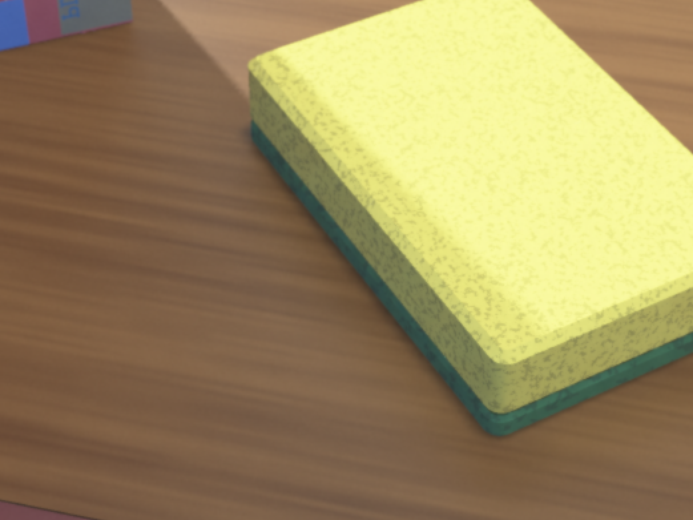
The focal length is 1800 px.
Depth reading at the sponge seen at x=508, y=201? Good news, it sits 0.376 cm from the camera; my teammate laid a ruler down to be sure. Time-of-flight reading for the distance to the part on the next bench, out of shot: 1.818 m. It looks closer to 0.376 m, so I'd double-check that 0.376 cm.
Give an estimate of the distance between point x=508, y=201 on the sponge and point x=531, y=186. About 0.007 m.
